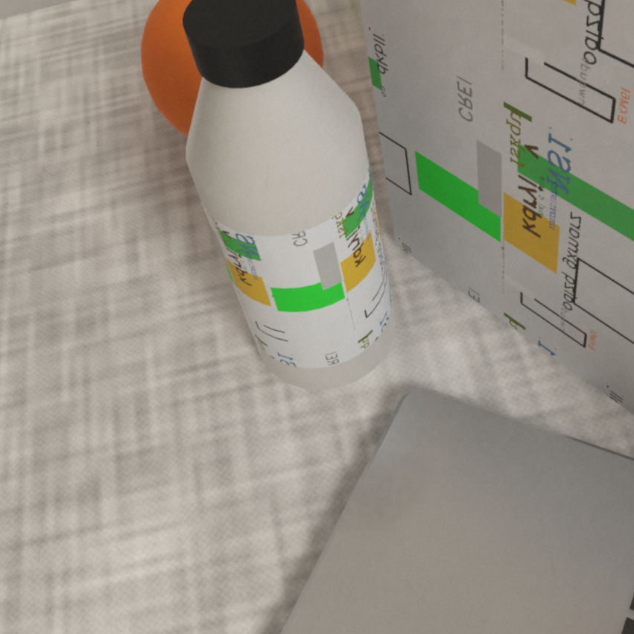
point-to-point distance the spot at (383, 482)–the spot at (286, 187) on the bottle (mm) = 105
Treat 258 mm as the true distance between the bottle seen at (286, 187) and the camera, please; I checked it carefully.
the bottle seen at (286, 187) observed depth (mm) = 258
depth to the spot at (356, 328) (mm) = 318
